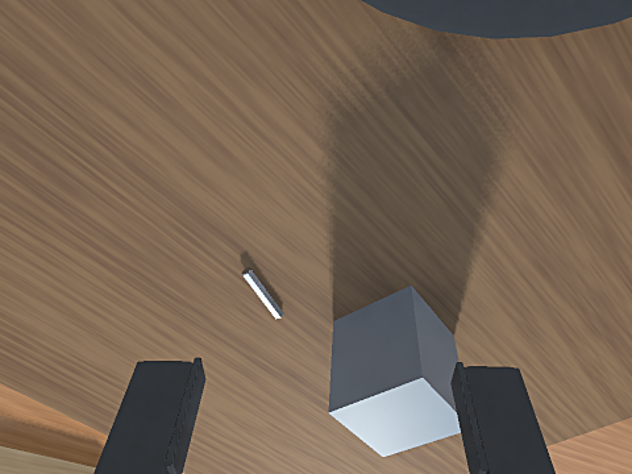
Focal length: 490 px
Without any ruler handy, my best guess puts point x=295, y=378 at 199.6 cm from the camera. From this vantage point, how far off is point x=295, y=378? Its depth is about 28 cm.
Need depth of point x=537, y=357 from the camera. Estimated at 25.6 cm.
